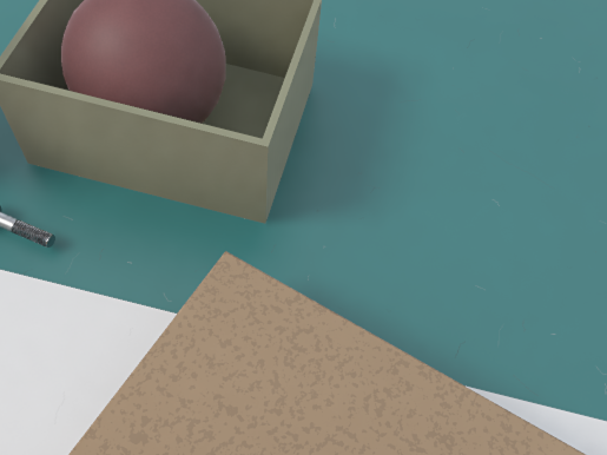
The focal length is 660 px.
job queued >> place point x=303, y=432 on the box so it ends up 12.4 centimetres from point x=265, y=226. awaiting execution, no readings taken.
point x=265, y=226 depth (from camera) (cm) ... 28.6
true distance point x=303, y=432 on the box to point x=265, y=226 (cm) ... 10.6
